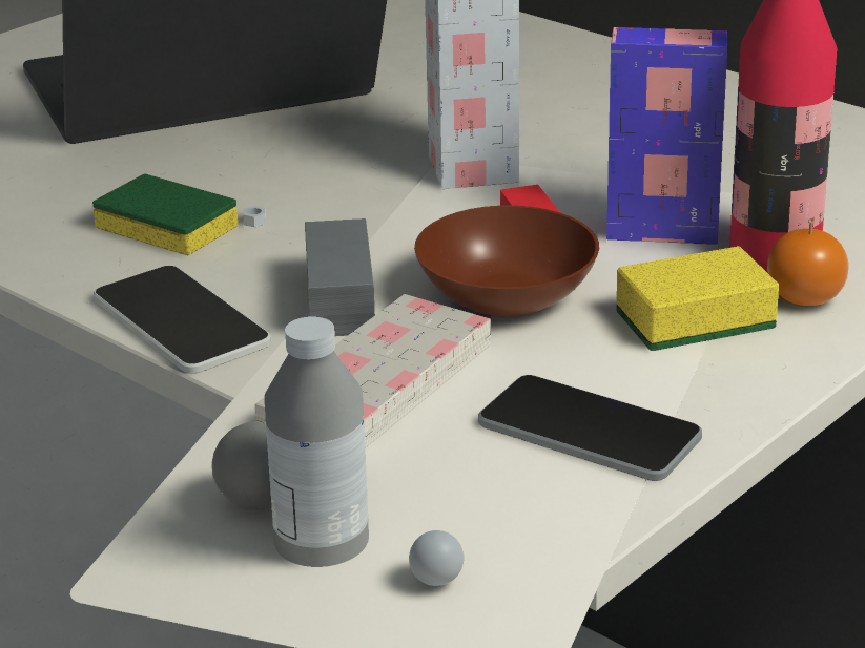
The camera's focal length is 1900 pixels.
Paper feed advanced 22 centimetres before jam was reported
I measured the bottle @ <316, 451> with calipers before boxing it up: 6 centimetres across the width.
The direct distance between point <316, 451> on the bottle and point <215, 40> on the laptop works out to 70.3 centimetres.
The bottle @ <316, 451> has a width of 6 centimetres.
